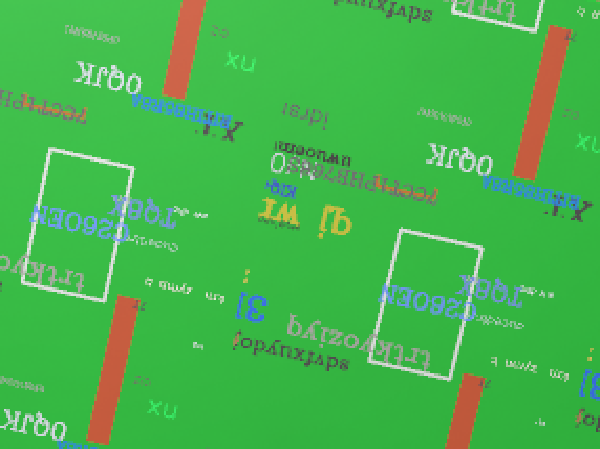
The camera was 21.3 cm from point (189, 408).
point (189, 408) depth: 21.3 cm
